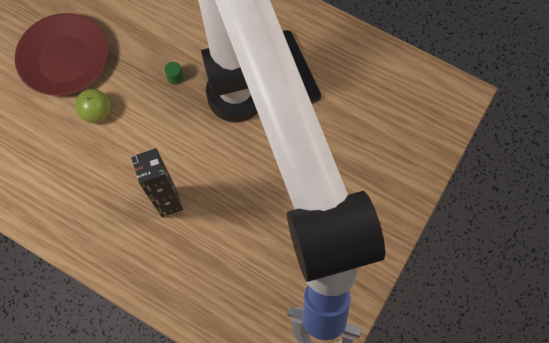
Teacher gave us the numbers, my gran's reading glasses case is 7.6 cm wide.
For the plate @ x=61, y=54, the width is 16.7 cm.
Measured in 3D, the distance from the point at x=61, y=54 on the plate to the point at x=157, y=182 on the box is 41.1 cm.
